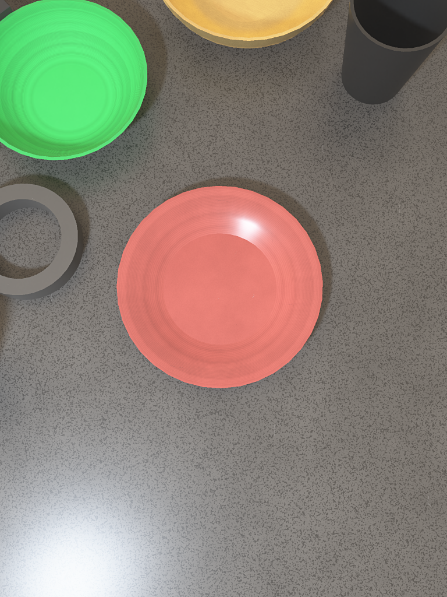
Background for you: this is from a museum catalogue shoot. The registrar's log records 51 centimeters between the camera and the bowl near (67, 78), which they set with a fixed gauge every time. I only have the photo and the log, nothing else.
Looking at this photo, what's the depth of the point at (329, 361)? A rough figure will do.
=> 47 centimeters.
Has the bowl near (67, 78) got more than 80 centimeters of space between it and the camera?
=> no
